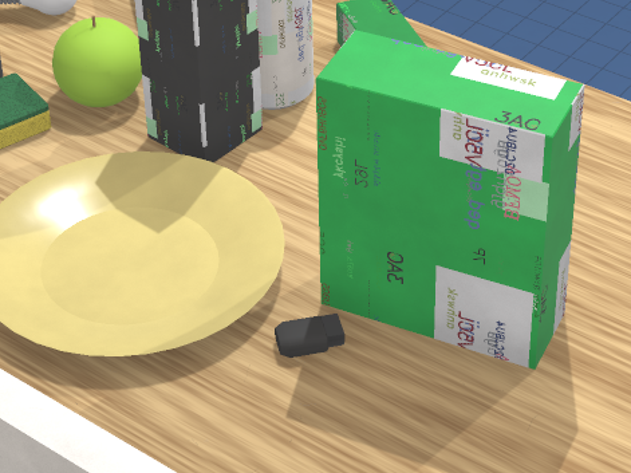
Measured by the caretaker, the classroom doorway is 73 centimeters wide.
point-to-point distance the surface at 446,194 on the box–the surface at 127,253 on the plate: 27.2 centimeters
